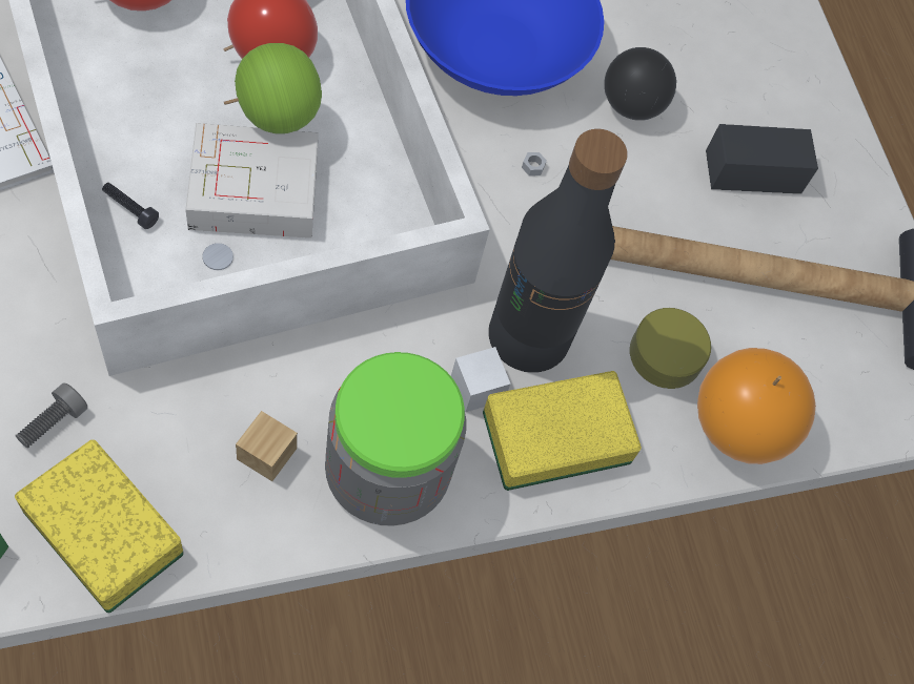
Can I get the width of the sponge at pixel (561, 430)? 65 mm
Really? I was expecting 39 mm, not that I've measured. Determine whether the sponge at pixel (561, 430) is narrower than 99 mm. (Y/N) Y
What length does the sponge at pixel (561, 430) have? 97 mm
